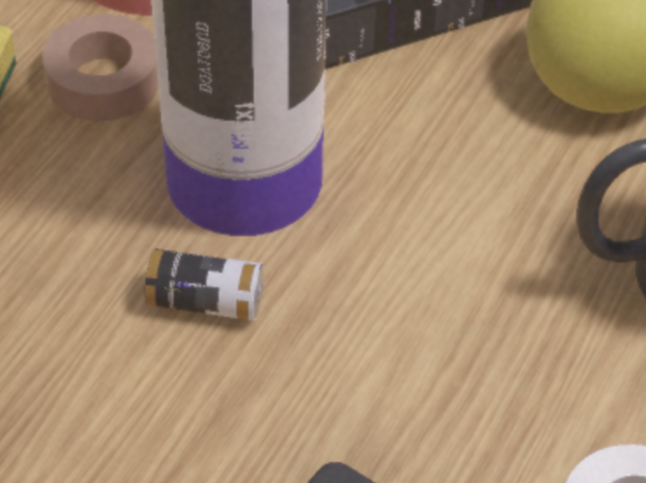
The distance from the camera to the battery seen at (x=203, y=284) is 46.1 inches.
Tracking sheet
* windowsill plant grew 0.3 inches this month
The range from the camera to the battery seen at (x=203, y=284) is 46.1 inches.
